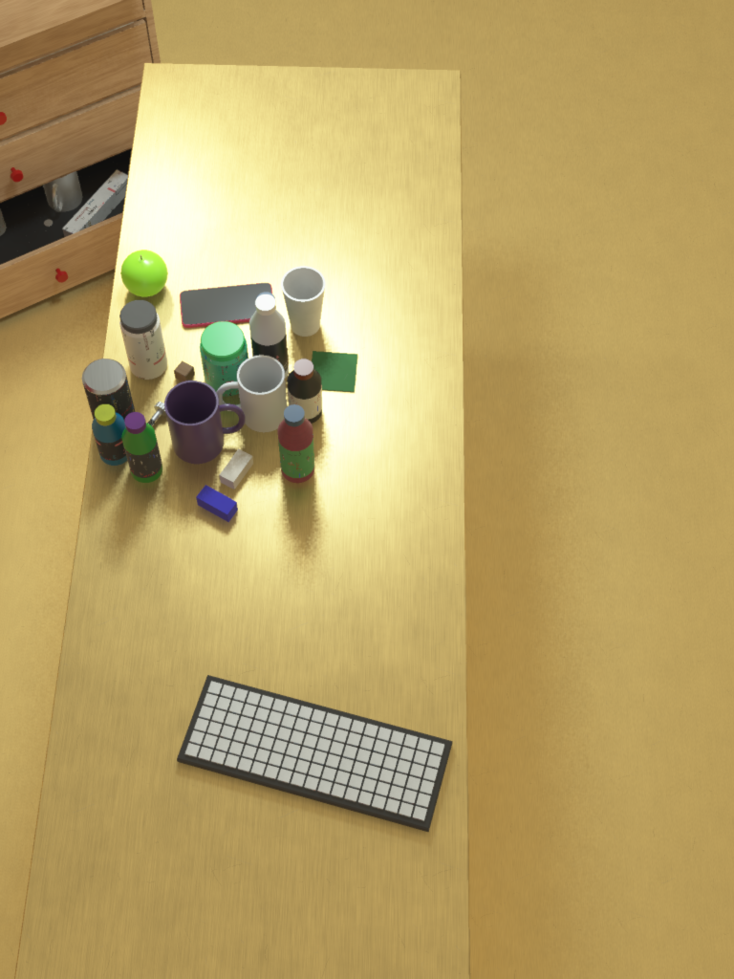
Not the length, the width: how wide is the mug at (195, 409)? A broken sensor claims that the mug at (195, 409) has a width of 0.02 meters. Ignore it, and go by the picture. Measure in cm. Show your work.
Distance from the camera ≈ 220.1 cm
Edges: (166, 395), (222, 444)
Size in pixels = √((222 - 166)² + (444 - 395)²) = 74 px
Focal length ≈ 1450 px
Real size = distance from the camera × size in pixels / focal length = 220.1 × 74 / 1450 = 11.2 cm
